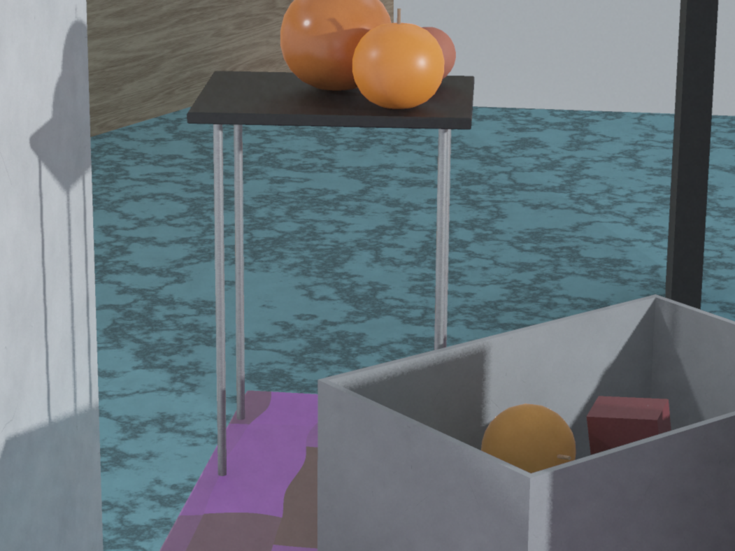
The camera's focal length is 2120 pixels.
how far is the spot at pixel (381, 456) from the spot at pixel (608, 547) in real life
0.15 meters.
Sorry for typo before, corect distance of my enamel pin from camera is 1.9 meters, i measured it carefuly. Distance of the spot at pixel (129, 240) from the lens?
4.64 meters.
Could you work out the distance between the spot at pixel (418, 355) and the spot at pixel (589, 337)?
0.15 meters.
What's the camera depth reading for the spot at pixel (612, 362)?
1.5 meters.
